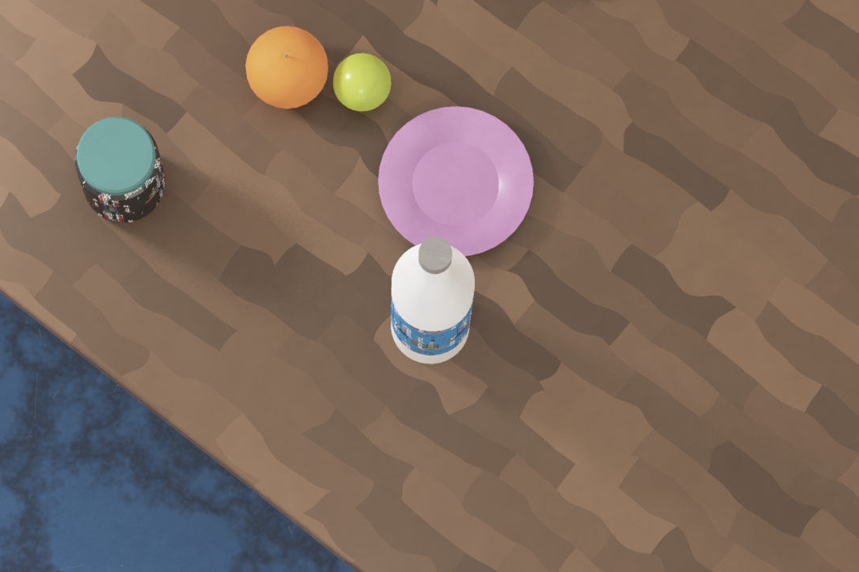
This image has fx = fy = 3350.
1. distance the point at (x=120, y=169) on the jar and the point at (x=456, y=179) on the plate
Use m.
0.34m
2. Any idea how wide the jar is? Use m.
0.08m
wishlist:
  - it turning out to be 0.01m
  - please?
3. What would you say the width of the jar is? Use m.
0.08m
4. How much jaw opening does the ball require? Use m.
0.06m
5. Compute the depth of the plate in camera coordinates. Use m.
3.28m
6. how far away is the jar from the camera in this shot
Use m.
3.17m
